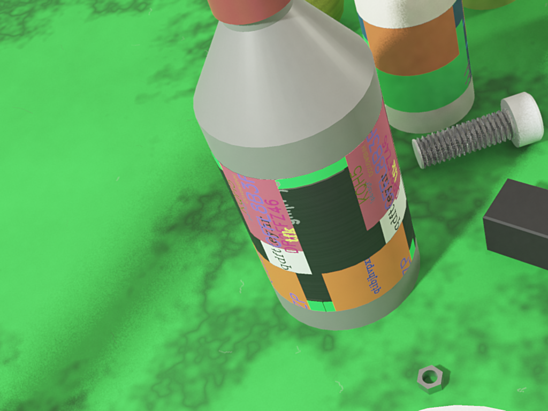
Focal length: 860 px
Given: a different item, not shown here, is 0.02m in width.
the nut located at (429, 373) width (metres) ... 0.011
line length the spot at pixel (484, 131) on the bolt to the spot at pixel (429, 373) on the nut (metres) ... 0.127
